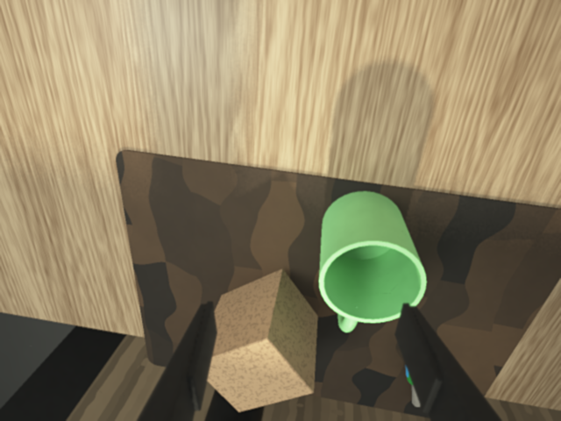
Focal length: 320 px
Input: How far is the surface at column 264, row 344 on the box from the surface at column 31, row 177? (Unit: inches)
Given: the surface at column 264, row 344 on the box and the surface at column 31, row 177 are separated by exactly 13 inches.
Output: 13 inches
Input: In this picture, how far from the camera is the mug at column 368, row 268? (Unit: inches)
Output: Around 13 inches
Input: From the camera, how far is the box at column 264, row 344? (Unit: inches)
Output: Around 12 inches
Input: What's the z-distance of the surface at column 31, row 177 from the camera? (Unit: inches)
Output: Around 15 inches
